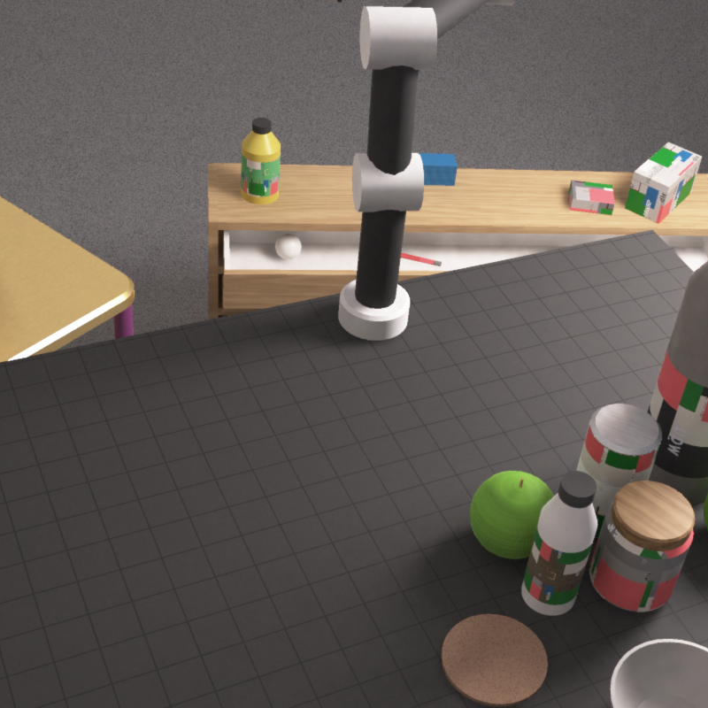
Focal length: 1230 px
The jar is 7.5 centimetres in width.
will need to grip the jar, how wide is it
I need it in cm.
7.5cm
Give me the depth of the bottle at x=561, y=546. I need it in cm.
102.4cm
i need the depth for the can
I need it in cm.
108cm
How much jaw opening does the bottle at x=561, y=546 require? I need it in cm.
4.8cm
